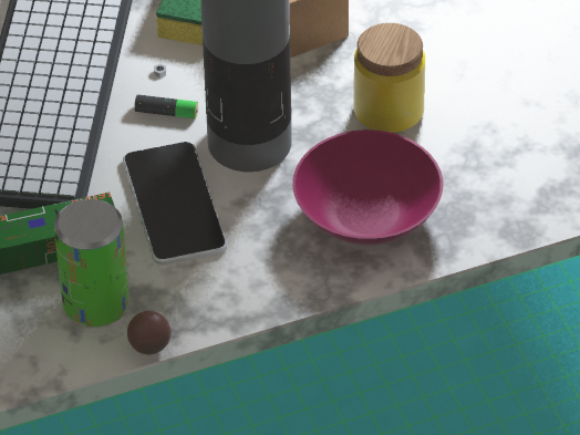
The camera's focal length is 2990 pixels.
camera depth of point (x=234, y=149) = 3.08 m.
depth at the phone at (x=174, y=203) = 3.06 m.
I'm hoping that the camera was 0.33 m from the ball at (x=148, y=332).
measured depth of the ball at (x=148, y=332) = 2.91 m.
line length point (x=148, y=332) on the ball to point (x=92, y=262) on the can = 0.09 m.
